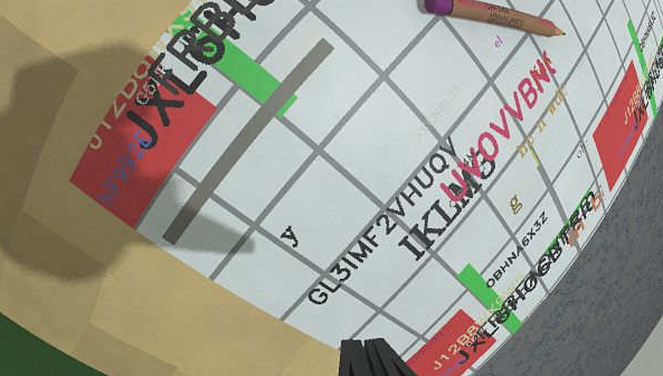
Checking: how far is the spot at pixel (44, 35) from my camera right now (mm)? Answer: 99
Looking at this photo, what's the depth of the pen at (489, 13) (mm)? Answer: 139
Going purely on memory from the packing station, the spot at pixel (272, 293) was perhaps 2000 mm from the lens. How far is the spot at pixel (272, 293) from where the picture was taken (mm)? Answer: 163
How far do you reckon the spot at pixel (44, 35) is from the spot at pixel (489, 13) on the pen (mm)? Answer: 209
